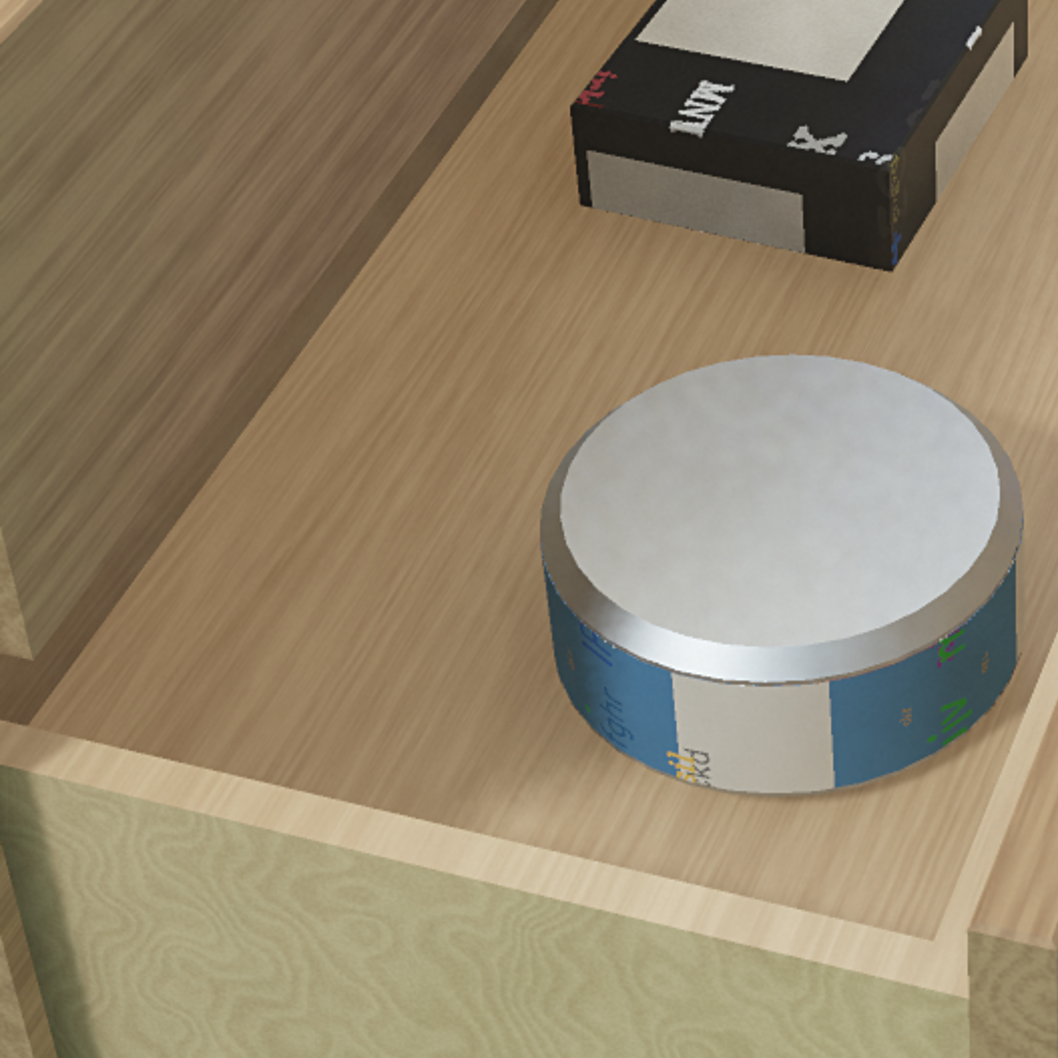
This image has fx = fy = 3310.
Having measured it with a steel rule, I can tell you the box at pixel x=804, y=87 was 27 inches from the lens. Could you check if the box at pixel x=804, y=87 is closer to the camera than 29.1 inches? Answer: yes
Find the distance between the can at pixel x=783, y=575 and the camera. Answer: 21.8 inches
